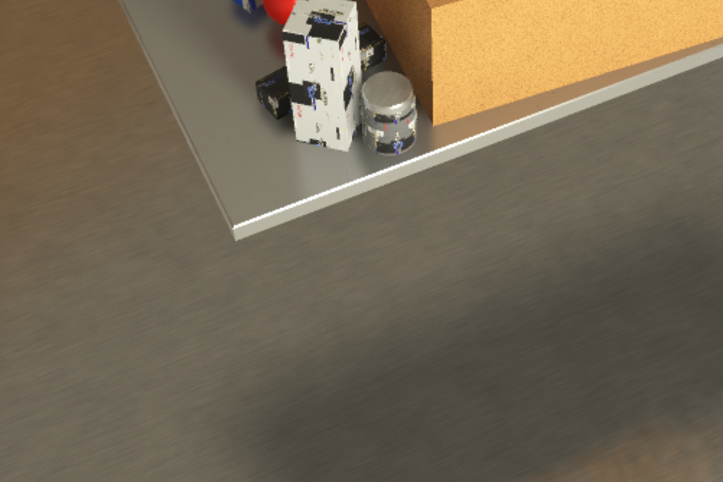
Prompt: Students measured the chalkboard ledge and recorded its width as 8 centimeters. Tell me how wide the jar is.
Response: ~7 centimeters

